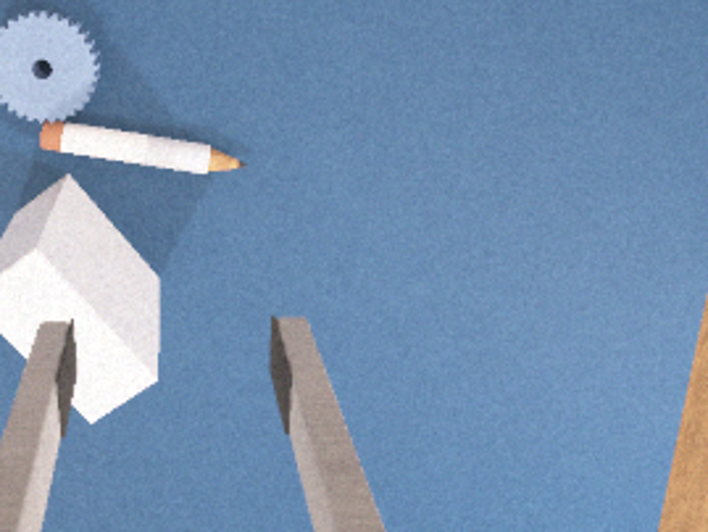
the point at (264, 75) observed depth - 0.315 meters
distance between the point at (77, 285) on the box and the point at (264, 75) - 0.143 meters
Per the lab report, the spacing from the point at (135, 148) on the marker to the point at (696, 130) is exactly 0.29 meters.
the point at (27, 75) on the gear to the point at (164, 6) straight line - 0.074 meters
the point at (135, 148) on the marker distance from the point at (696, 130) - 0.29 meters
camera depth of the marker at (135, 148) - 0.296 meters
